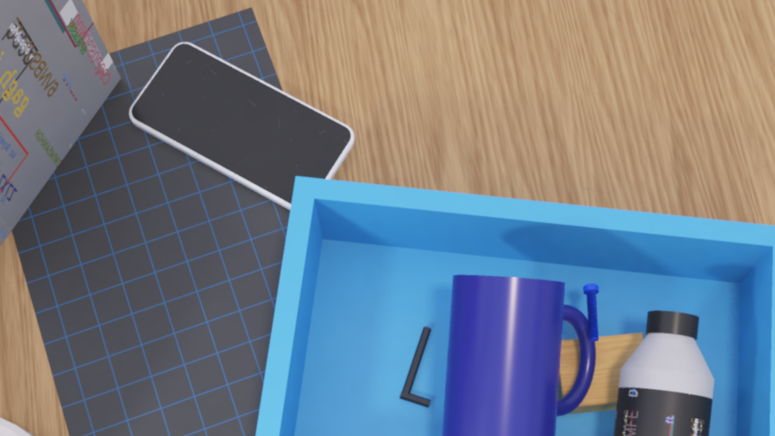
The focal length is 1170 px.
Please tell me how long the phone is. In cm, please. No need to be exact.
roughly 14 centimetres

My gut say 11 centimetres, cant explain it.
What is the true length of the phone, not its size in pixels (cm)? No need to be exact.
roughly 14 centimetres

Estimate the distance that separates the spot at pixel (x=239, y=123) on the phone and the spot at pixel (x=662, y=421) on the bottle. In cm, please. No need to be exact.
roughly 34 centimetres

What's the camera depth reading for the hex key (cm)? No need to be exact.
roughly 74 centimetres

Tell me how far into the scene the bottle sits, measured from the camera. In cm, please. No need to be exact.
roughly 66 centimetres

